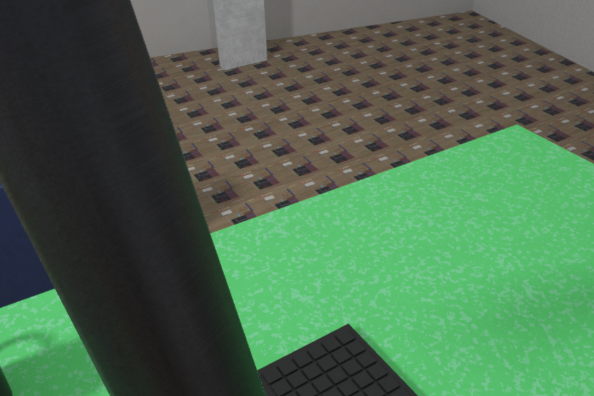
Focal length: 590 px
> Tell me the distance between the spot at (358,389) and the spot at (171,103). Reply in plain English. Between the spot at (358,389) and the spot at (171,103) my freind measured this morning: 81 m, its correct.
About 2.467 m, going by the photo. Is 81 m a typo?
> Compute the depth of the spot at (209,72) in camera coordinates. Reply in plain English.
It's about 3.19 m away.
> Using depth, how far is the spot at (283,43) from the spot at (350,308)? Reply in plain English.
My estimate is 2.997 m.
